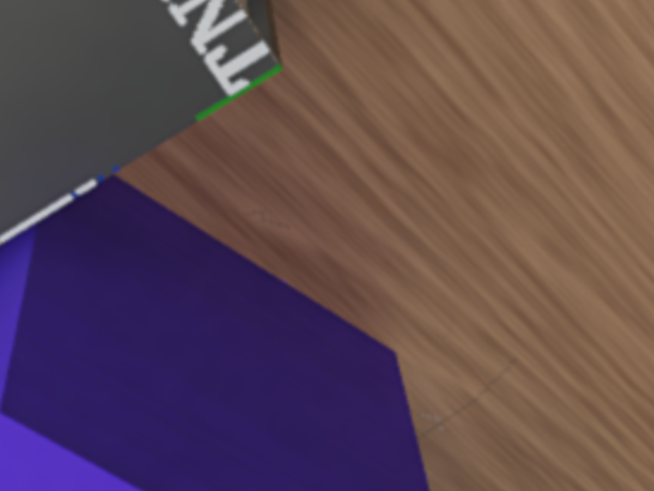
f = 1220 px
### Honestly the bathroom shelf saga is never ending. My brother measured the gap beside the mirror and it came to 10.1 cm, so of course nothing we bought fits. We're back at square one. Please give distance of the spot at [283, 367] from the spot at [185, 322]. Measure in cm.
1.6

